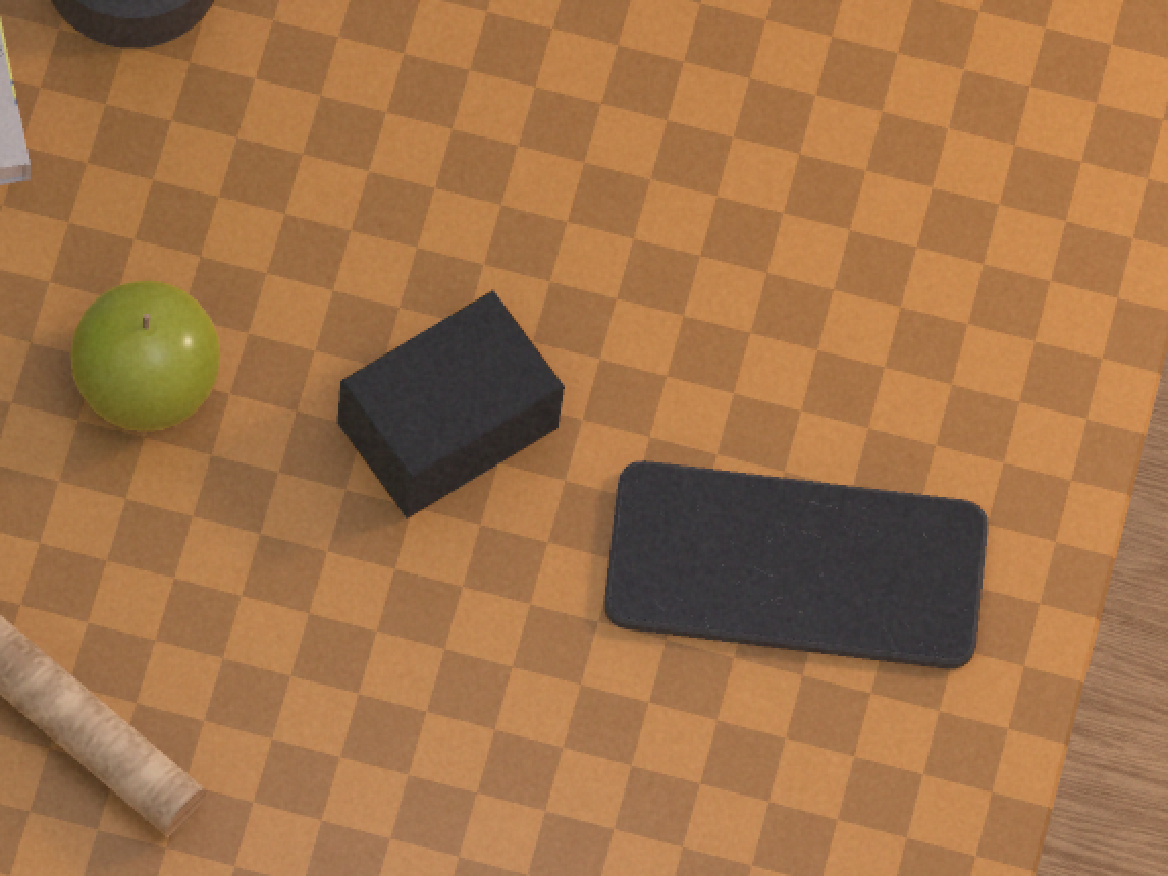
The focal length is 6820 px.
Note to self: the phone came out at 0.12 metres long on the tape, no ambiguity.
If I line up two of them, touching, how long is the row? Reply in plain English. That would be 0.24 metres.
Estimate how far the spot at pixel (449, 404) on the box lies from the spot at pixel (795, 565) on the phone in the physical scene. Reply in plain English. It comes to 0.12 metres.
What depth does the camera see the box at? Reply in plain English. Depth: 2.2 metres.
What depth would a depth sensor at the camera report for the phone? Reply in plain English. That's 2.21 metres.
